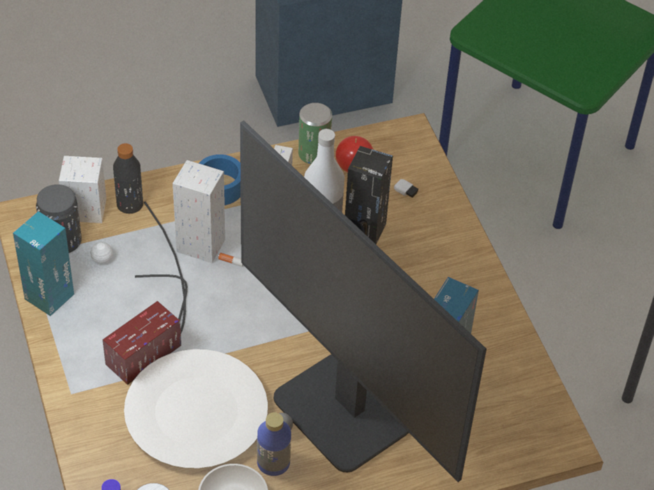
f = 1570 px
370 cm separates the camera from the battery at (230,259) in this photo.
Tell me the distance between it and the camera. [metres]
3.7

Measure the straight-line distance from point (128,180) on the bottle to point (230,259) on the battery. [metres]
0.31

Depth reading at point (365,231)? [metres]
3.7

